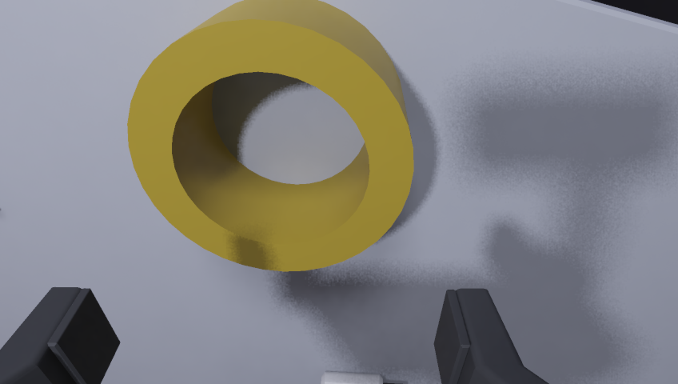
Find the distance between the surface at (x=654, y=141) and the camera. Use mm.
Roughly 193 millimetres
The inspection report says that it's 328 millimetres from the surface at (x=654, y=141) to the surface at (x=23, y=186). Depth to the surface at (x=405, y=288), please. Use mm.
Roughly 258 millimetres
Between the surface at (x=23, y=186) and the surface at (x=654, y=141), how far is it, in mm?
328 millimetres
